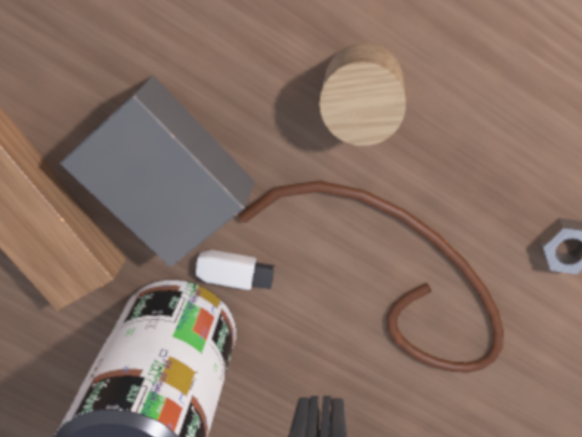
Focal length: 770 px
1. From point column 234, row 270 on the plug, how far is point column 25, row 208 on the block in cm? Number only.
11
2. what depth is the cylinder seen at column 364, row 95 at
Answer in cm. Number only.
34.9
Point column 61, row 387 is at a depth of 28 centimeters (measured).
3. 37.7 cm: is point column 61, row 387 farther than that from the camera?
no
